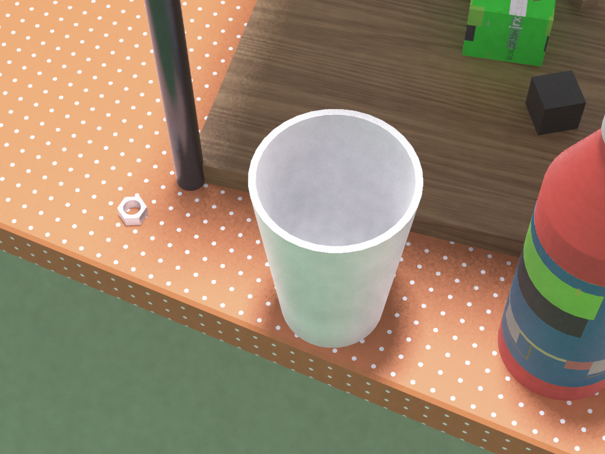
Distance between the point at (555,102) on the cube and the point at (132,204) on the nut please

21.8 centimeters

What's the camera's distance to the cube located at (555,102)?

56.2 centimeters

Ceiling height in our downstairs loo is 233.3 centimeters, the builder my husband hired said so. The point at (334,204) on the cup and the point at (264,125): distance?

8.3 centimeters

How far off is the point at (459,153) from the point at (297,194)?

10.7 centimeters

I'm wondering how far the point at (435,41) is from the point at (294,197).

15.6 centimeters

